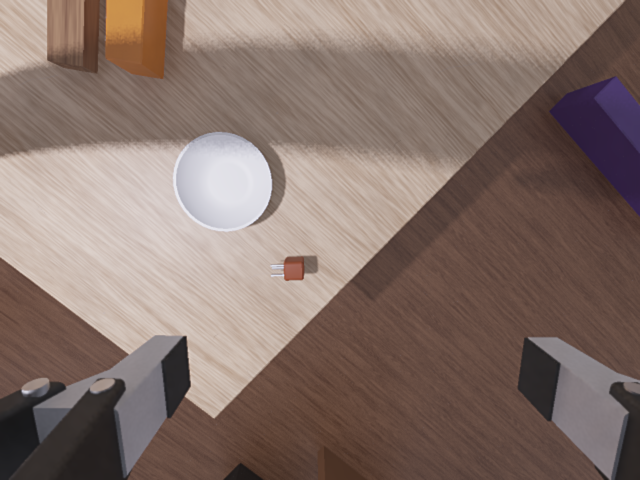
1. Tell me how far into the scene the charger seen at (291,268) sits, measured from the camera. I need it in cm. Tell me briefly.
Close to 37.7 cm.
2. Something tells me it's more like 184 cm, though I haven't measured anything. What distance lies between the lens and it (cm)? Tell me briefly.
The camera is 37.7 cm from the charger seen at (291,268).
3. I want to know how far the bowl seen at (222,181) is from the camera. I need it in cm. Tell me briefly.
38.5 cm.
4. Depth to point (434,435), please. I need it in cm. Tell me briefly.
Close to 152.5 cm.
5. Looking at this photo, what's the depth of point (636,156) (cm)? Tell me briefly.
It's about 111.1 cm away.
